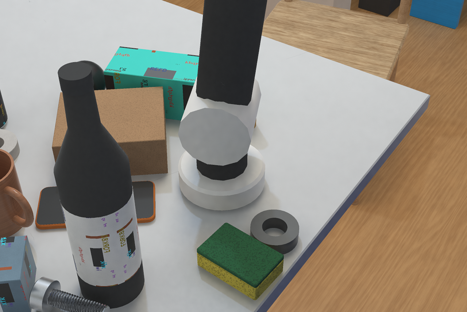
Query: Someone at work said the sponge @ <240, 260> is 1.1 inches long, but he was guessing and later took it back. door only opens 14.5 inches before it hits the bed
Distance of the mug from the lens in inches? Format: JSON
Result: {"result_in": 32.9}
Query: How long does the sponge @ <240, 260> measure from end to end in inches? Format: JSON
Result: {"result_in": 3.7}
